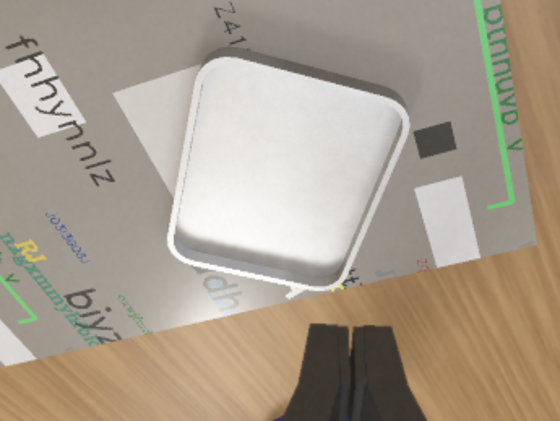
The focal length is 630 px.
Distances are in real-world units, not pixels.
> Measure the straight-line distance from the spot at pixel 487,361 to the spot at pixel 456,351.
roughly 24 millimeters
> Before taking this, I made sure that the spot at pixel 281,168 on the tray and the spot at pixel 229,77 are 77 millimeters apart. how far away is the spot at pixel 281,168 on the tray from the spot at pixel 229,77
77 millimeters
